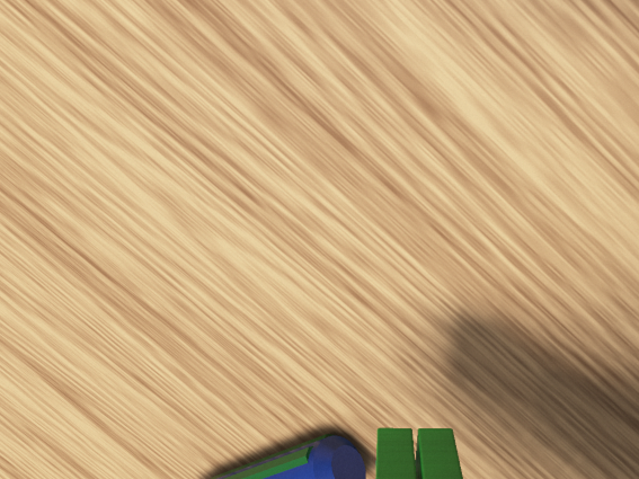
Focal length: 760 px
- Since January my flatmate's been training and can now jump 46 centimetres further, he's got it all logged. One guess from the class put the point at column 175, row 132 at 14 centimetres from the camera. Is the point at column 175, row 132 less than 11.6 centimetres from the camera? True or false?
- False.
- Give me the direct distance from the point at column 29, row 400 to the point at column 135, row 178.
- 11 centimetres or so.
